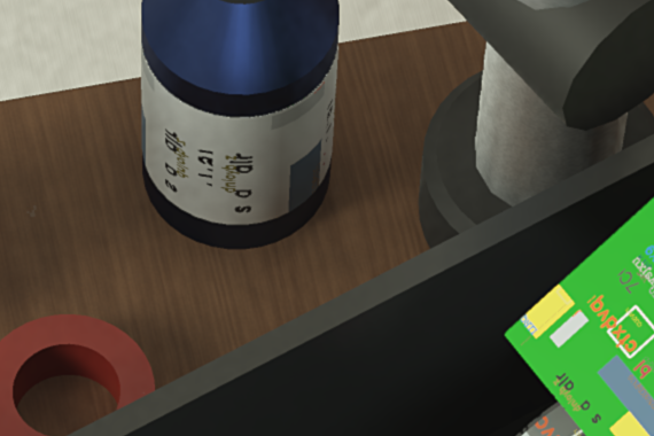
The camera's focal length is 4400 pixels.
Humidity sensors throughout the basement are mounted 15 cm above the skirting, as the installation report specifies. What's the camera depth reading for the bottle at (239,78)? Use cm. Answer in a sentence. It's 127 cm away.
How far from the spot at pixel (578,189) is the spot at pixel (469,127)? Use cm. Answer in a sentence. They're about 12 cm apart.
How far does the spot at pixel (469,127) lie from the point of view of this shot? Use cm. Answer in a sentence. It's roughly 134 cm from the lens.
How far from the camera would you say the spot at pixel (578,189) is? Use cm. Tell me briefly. 123 cm or so.
